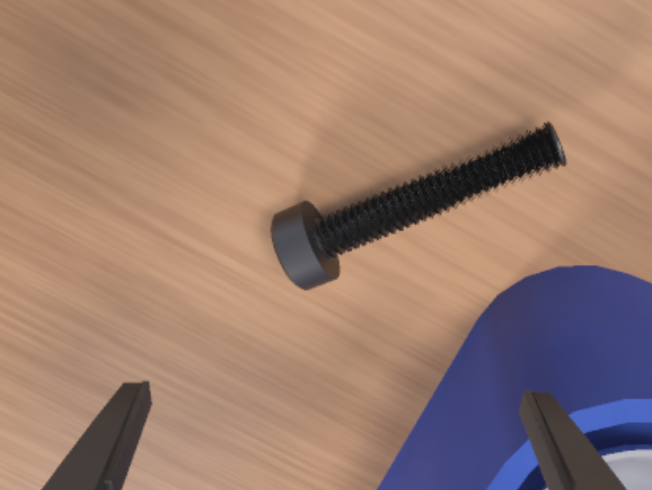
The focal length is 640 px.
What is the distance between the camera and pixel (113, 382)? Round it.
approximately 28 centimetres
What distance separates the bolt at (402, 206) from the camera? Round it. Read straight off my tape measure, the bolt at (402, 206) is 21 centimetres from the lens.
21 centimetres
